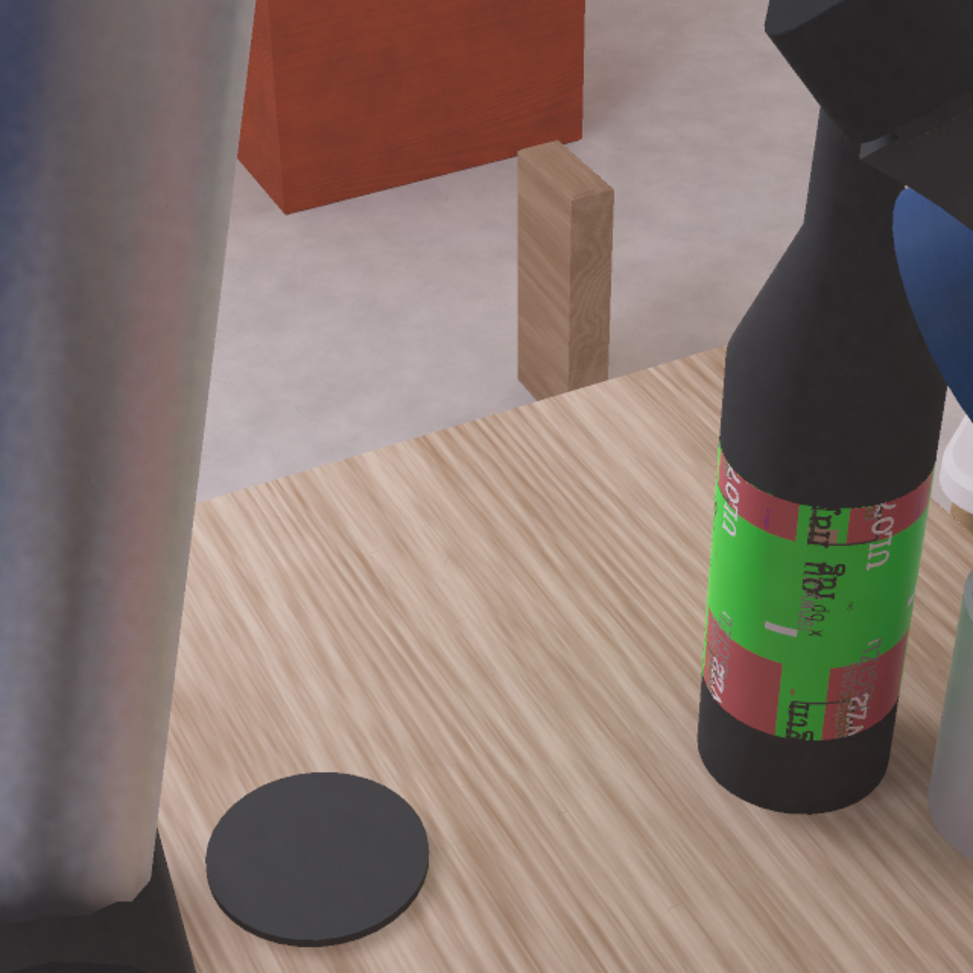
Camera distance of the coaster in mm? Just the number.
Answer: 766
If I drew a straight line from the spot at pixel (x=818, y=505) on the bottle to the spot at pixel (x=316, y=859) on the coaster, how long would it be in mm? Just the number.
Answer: 233
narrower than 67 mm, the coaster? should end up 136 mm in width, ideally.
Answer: No
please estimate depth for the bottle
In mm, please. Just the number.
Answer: 691
